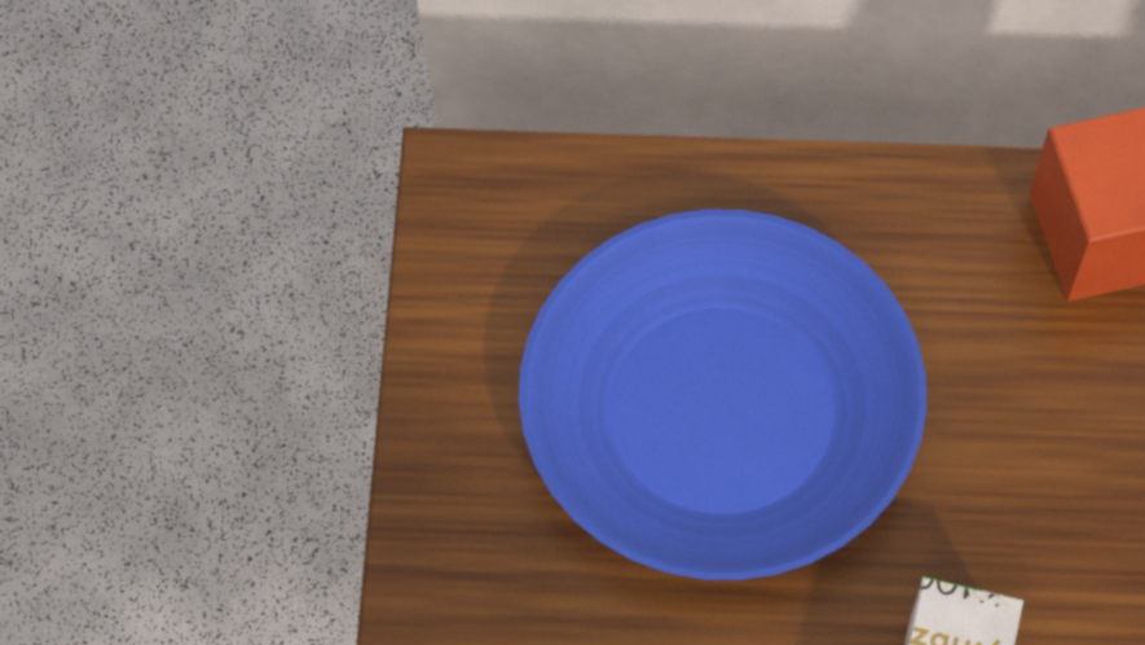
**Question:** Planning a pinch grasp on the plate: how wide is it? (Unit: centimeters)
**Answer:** 16.2

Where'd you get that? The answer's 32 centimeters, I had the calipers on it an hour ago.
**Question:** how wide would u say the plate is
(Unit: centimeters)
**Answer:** 32

